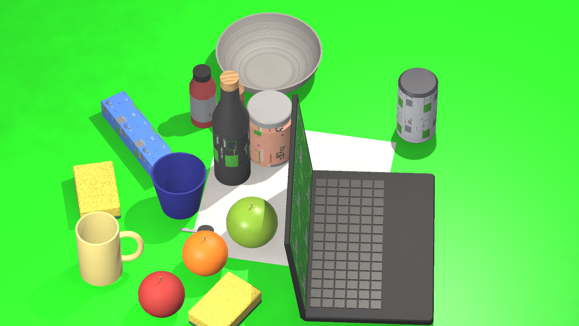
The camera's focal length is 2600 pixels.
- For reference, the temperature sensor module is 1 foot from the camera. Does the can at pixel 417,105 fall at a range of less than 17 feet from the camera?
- Yes
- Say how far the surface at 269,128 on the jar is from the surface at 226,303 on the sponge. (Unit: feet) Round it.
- Approx. 1 foot
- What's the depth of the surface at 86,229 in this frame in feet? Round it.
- Approx. 13 feet
